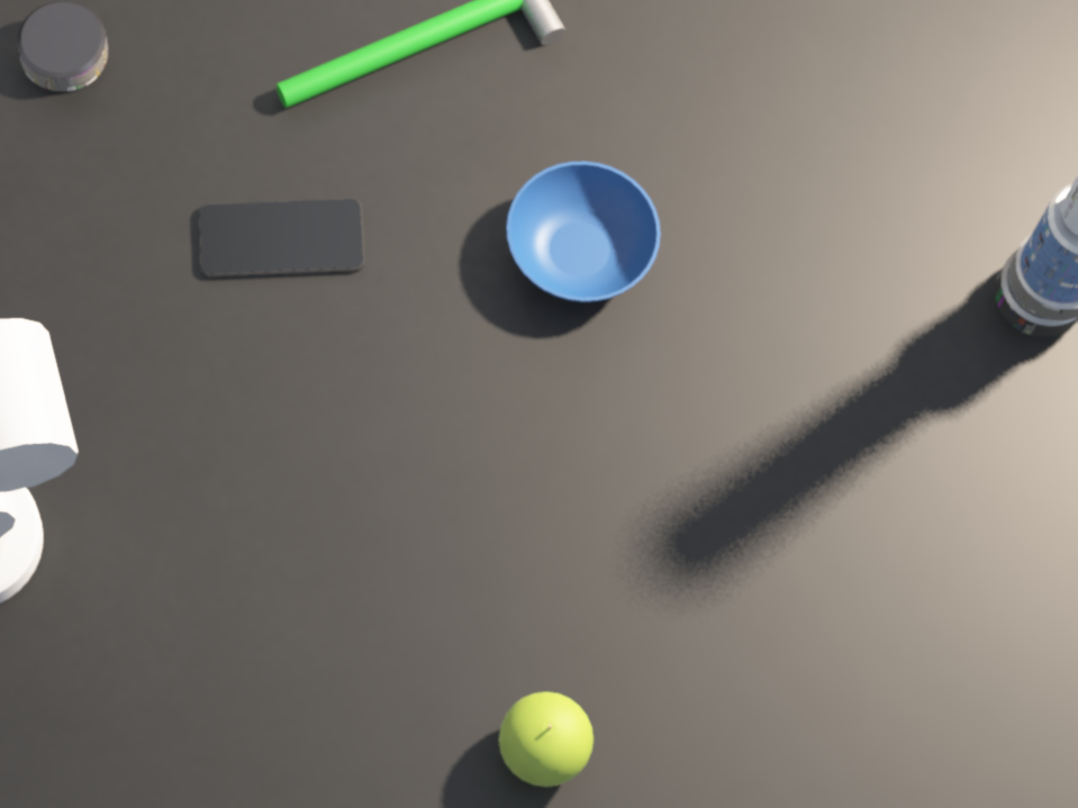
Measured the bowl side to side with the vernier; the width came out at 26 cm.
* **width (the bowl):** 26 cm
